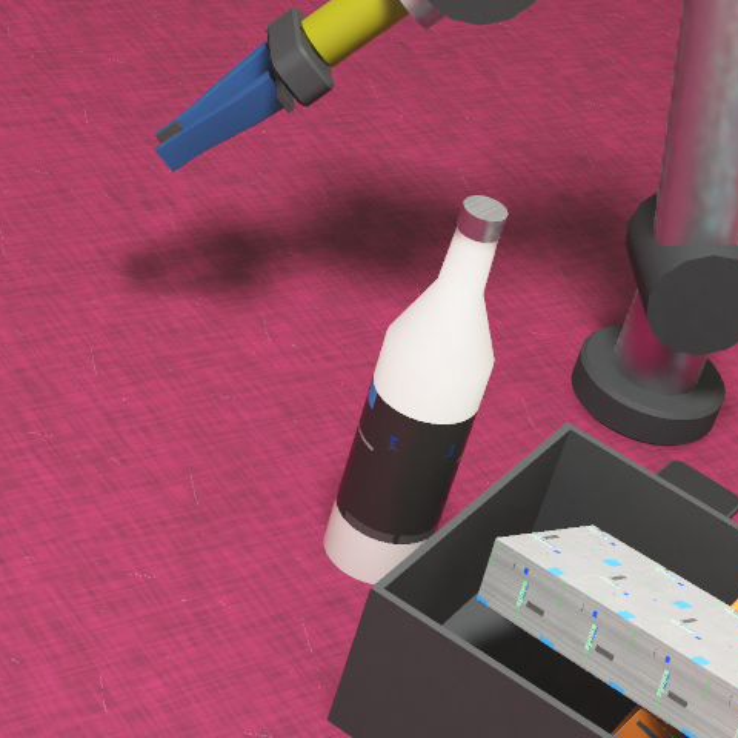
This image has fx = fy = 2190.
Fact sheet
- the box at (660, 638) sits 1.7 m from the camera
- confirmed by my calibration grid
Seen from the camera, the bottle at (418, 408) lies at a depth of 1.84 m.
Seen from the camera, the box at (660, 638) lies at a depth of 1.7 m.
